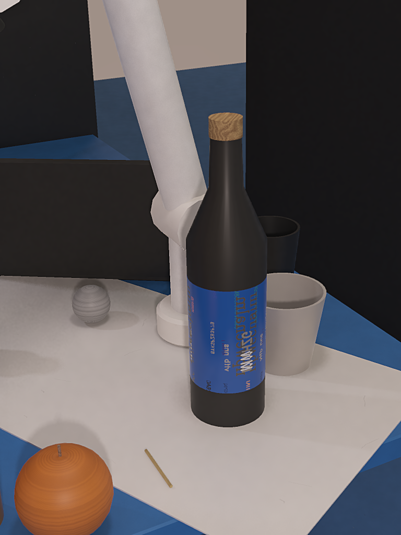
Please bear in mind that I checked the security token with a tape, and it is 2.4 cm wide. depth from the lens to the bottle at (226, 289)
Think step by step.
Physical size ≈ 7.4 cm
Edge pixels: (186, 270), (266, 270)
Size in pixels = 266 - 186 = 80 px
Focal length ≈ 790 px
Depth = focal length × physical size / size in pixels = 790 × 7.4 / 80 = 73.1 cm
